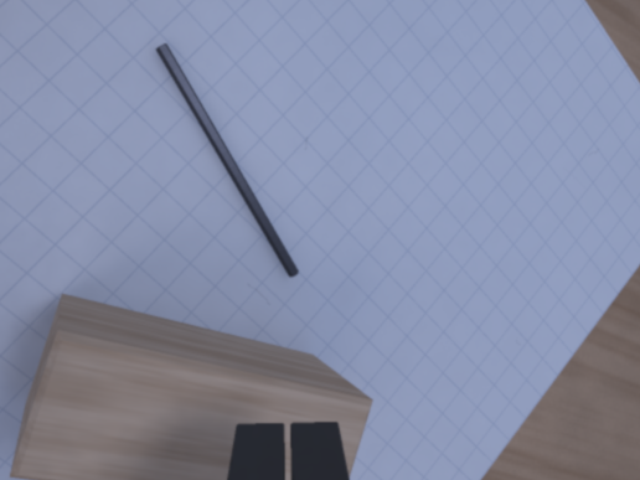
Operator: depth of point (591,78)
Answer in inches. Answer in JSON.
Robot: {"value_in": 9}
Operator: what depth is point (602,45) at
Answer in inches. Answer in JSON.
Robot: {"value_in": 9}
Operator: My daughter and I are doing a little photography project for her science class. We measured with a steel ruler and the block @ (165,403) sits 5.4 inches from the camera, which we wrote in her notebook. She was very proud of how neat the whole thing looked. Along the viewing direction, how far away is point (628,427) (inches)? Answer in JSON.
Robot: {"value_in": 10.3}
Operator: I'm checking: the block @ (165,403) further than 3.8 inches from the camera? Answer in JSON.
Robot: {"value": true}
